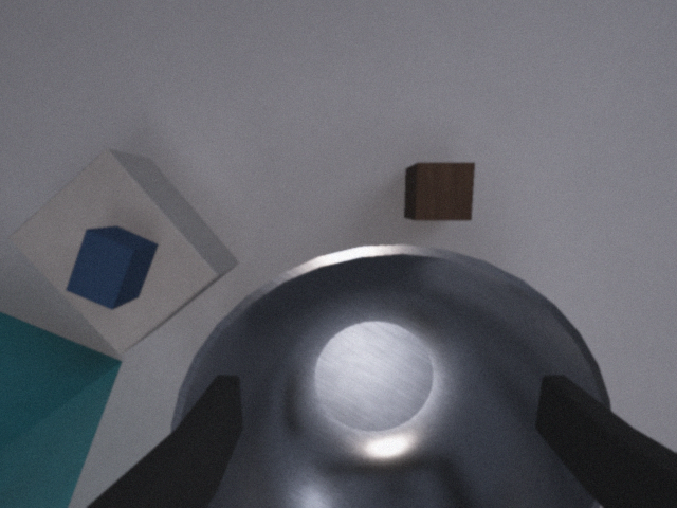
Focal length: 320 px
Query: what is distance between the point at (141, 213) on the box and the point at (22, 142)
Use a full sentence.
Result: In the real scene, the point at (141, 213) on the box and the point at (22, 142) are separated by 91mm, point to point.
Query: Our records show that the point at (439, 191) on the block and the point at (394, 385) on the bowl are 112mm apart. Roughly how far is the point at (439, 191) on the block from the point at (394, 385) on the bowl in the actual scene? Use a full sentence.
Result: The straight-line distance between the point at (439, 191) on the block and the point at (394, 385) on the bowl is 112mm.
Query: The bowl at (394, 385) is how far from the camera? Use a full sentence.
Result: The bowl at (394, 385) has a depth from the camera of 185mm.
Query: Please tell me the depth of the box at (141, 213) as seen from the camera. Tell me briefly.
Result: The depth of the box at (141, 213) is 141mm.
